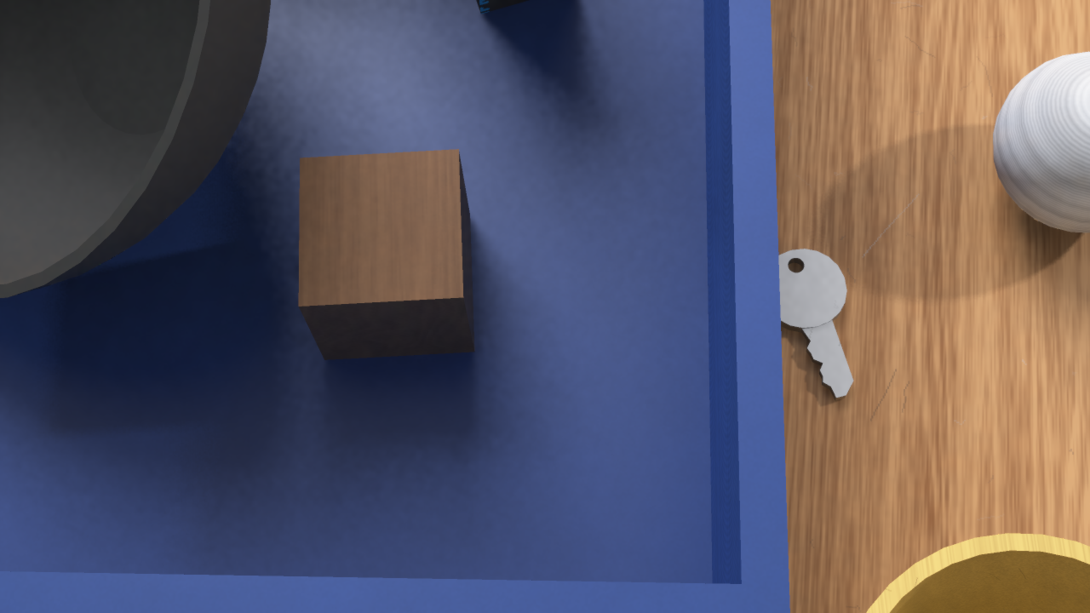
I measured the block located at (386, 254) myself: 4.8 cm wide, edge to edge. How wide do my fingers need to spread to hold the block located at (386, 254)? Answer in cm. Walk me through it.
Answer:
Real size = 4.8 cm (given)
No estimate is needed, so the answer is 4.8 cm.
